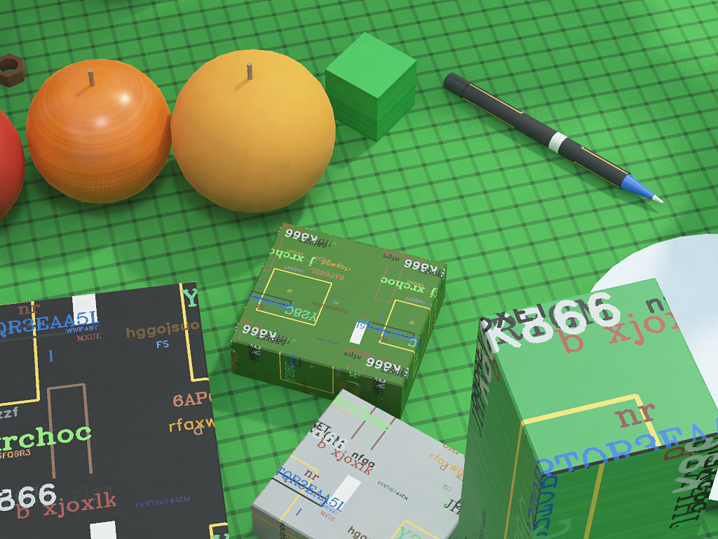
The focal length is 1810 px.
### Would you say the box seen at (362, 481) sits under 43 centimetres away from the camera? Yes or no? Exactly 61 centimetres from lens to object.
No

